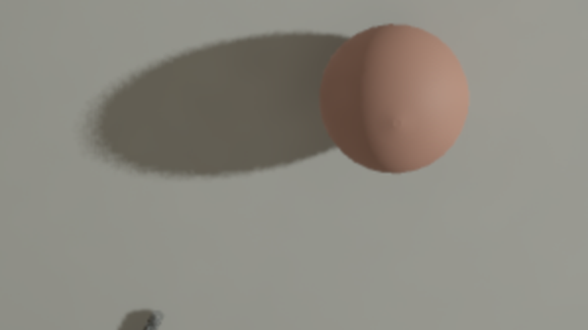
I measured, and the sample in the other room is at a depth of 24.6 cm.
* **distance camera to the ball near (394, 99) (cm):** 20.9
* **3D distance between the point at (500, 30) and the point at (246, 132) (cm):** 7.9
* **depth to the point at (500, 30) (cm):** 24
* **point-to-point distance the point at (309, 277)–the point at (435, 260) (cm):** 3.9
